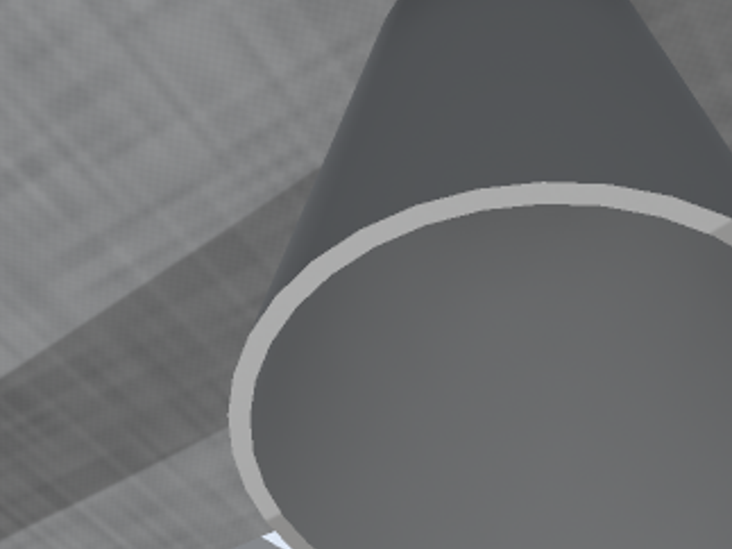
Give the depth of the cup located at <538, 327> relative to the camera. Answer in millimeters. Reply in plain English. The camera is 220 mm from the cup located at <538, 327>.
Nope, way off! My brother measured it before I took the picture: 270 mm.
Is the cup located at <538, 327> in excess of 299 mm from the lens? nope
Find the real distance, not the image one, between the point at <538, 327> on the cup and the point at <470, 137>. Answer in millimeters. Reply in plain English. 109 mm
